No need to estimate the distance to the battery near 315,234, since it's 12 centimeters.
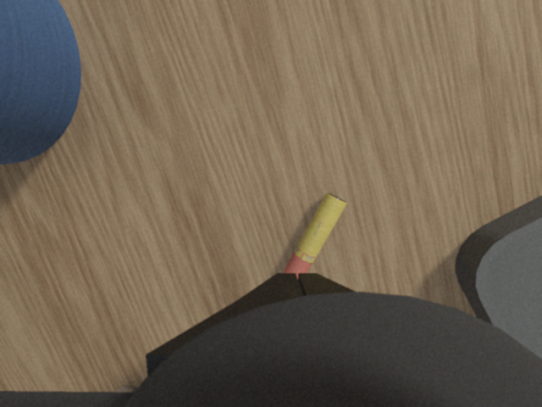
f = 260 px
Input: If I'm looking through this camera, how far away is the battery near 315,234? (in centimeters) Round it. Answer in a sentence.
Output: Relative to the camera, the battery near 315,234 sits at a depth of 12 centimeters.
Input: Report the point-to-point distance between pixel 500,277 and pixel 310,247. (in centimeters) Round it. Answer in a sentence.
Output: In the real scene, pixel 500,277 and pixel 310,247 are separated by 10 centimeters, point to point.
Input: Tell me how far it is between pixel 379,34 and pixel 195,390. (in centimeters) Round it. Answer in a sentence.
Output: Taking depth into account, pixel 379,34 and pixel 195,390 are 14 centimeters apart.
